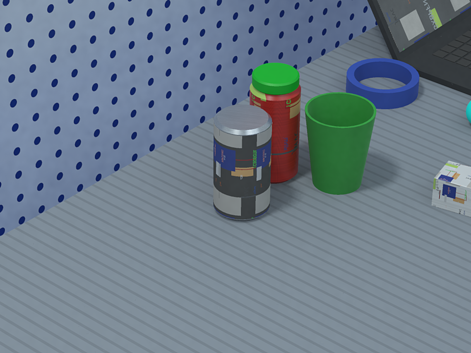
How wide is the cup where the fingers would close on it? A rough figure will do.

7 cm

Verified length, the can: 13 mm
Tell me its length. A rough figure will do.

13 mm can't be right. It looks like about 13 cm.

